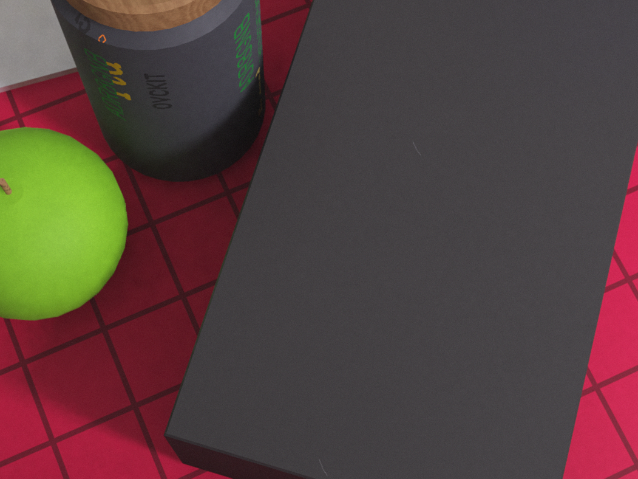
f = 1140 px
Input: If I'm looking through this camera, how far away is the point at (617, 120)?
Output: 431 millimeters
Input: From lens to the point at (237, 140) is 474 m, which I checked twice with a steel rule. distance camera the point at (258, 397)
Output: 394 millimeters
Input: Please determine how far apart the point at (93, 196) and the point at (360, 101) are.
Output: 107 millimeters
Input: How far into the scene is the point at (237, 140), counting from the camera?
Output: I think there's been a mix-up: it looks like 474 millimeters, not 474 m.
